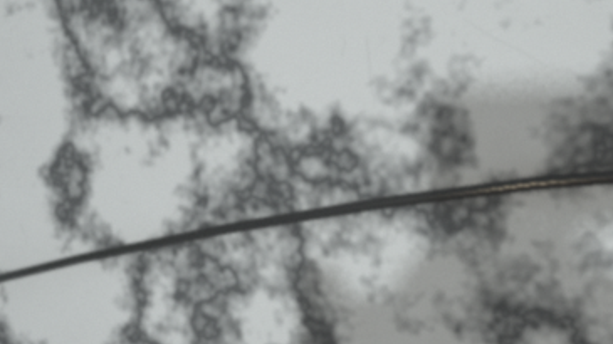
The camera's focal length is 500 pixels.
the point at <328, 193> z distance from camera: 21.3 cm
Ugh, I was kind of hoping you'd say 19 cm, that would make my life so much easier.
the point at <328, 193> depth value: 21.3 cm
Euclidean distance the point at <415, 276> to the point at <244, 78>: 11.2 cm
